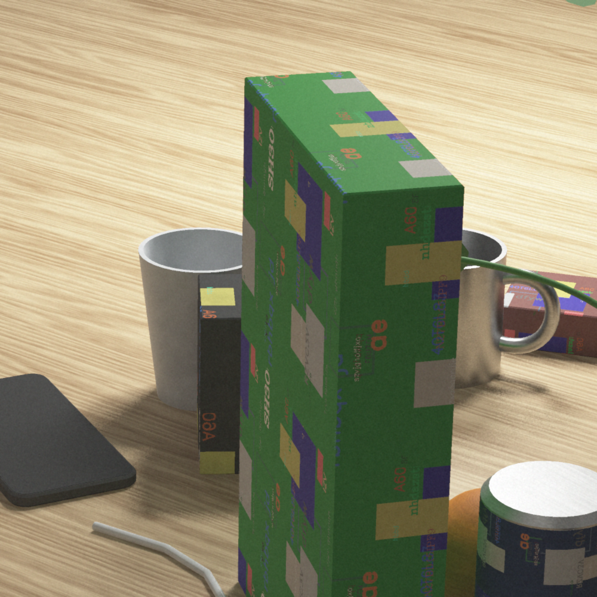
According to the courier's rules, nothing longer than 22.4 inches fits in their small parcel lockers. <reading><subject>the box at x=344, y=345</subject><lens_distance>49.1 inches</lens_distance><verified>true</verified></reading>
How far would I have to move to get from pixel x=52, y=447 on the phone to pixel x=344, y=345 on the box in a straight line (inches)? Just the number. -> 18.6
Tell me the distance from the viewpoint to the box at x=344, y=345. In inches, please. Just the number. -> 49.1
